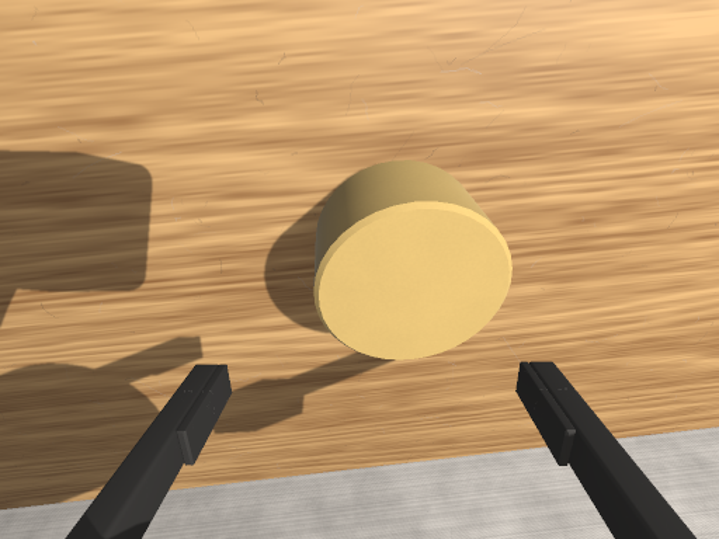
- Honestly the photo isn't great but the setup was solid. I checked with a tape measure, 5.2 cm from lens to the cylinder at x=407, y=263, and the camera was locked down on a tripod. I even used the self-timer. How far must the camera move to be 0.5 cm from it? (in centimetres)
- 4.7 cm
